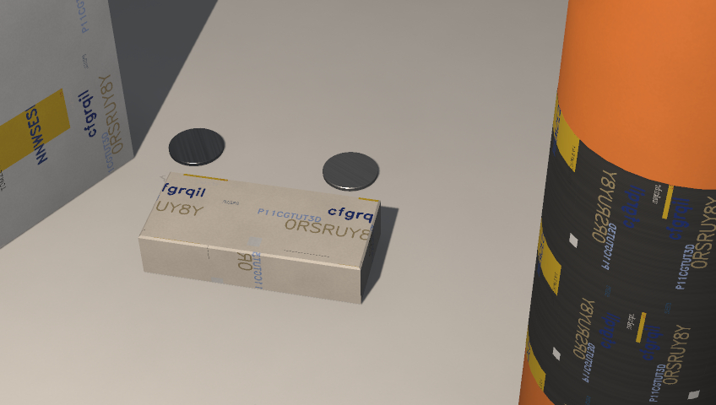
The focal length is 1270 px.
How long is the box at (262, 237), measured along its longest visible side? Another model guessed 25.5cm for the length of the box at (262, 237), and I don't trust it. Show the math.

Distance from the camera ≈ 51.7 cm
Opposite edges: (147, 218), (375, 253)
Size in the image = √((375 − 147)² + (253 − 218)²) = 231 px
Physical size = distance from the camera × size in the image / focal length = 51.7 × 231 / 1270 = 9.4 cm
